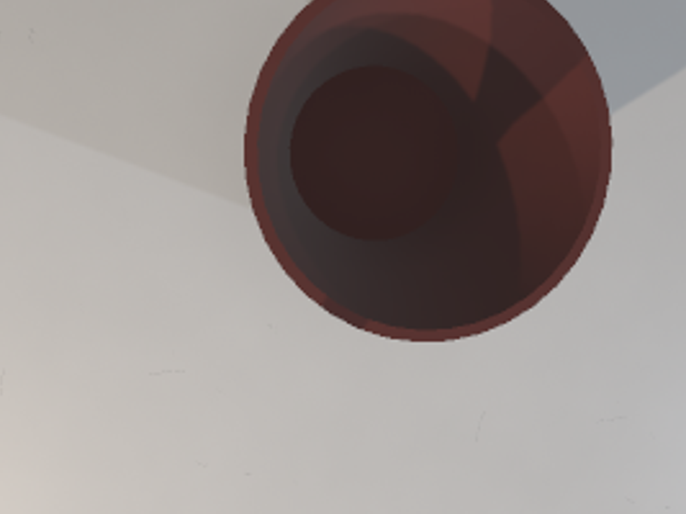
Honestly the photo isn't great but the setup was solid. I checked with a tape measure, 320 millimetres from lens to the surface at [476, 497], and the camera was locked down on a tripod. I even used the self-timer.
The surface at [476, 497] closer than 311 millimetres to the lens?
no

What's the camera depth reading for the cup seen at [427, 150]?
298 millimetres

